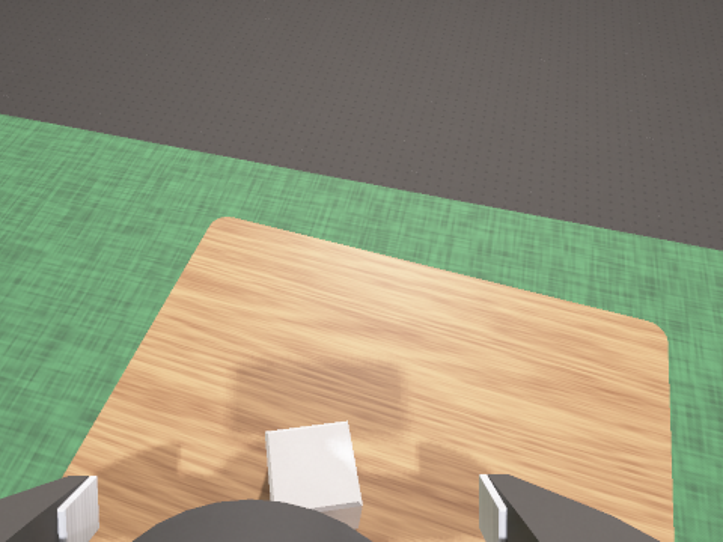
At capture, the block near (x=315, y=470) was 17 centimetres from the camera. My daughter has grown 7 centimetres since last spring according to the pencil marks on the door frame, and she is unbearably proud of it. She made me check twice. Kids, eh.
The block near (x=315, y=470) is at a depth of 17 centimetres.
